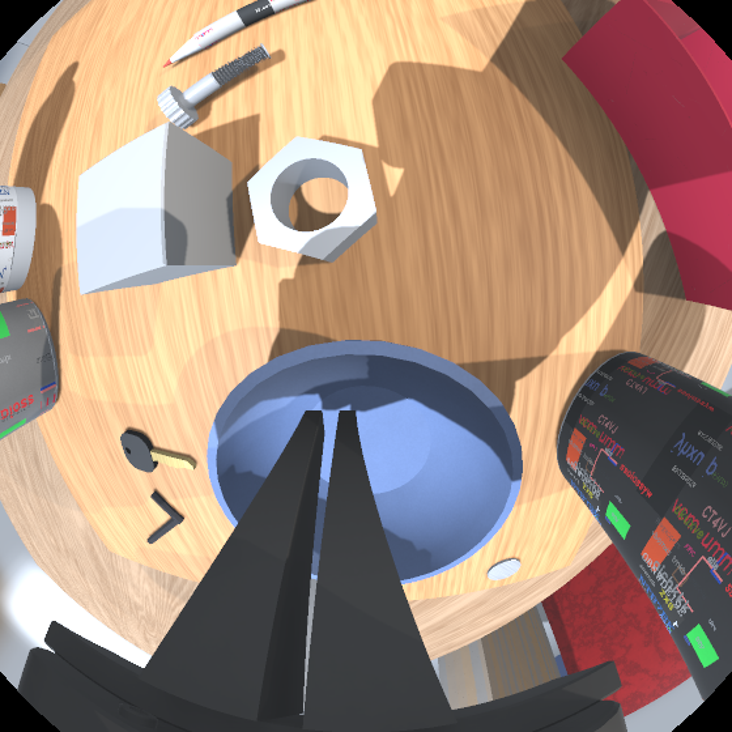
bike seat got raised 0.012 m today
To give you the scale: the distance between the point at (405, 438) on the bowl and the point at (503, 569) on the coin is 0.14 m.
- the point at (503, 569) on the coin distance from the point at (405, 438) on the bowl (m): 0.14
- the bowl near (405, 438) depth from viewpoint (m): 0.12
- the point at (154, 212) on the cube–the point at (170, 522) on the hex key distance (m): 0.19
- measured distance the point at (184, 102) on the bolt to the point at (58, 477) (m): 0.34
